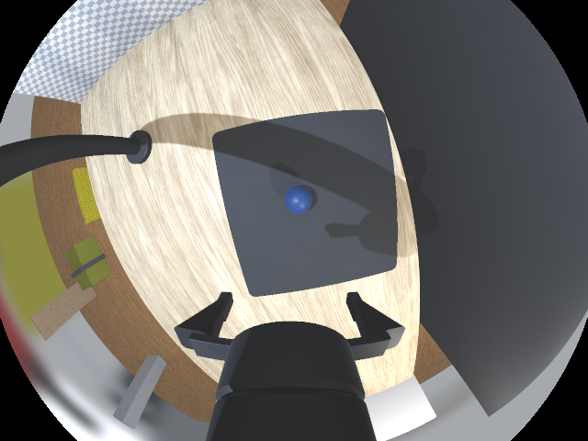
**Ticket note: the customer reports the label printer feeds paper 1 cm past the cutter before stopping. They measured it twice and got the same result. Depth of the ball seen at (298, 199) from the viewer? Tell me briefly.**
Somewhere near 36 cm.

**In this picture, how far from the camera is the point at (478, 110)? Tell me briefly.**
Depth: 26.3 cm.

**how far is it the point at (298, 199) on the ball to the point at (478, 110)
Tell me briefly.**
Looks like 51.8 cm.

